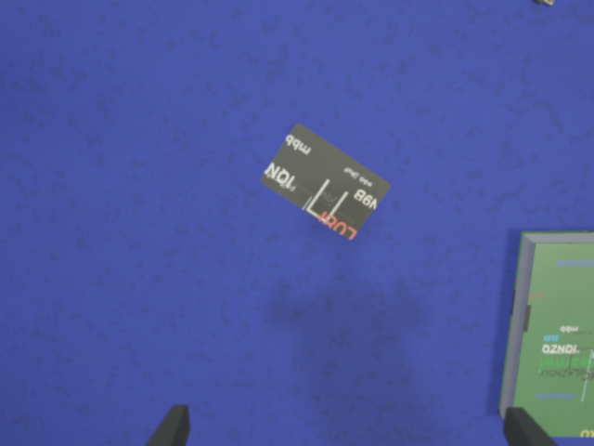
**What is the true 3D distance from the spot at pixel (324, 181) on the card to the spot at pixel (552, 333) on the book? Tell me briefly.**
Straight line: 211 millimeters.

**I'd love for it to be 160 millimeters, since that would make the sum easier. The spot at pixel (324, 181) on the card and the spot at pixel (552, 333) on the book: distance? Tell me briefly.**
roughly 211 millimeters

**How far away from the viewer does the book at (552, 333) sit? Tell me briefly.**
386 millimeters or so.

